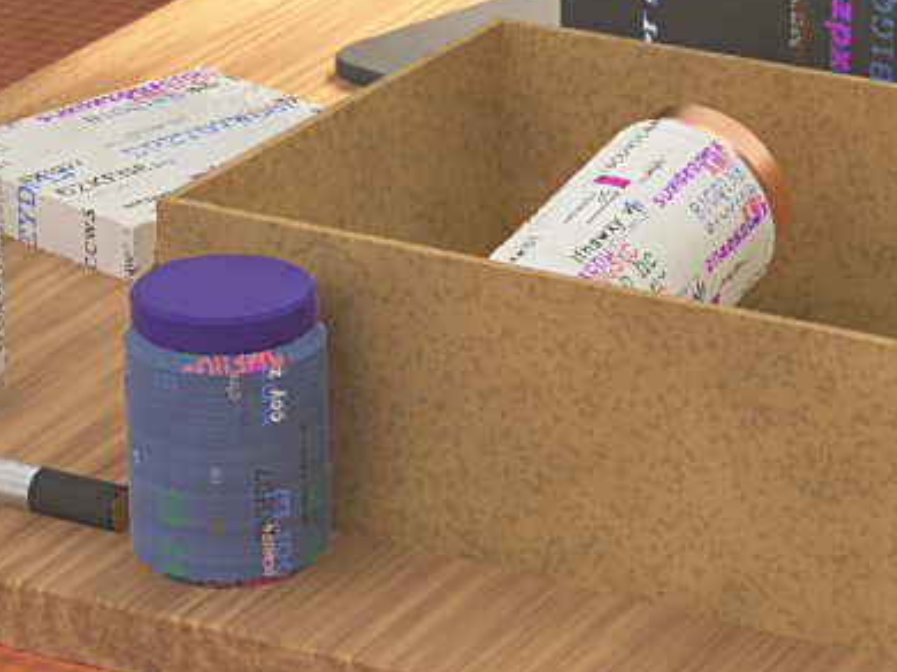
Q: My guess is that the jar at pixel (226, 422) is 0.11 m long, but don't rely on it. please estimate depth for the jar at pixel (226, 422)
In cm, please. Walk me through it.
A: Actual span ≈ 12.5 cm
Edges: (221, 254), (234, 587)
Span in the image = √((234 - 221)² + (587 - 254)²) = 333 px
Focal length ≈ 4530 px
Depth = focal length × actual span / span in the image = 4530 × 12.5 / 333 = 170.0 cm
